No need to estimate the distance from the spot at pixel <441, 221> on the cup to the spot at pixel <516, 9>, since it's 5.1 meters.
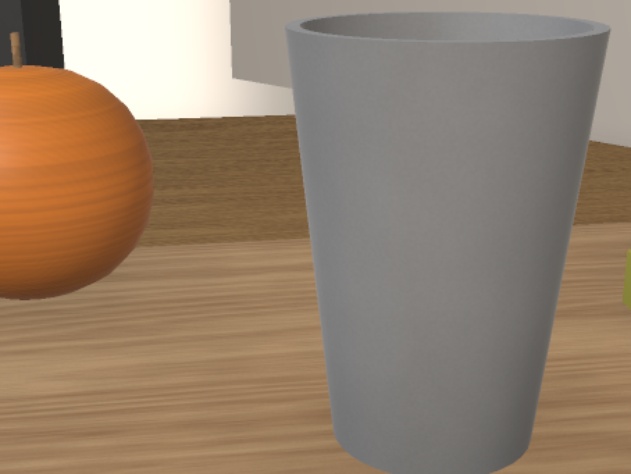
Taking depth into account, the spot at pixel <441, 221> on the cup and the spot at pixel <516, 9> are 5.1 meters apart.
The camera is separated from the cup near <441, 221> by 0.233 meters.
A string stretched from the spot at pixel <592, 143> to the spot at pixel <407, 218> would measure 4.821 meters.
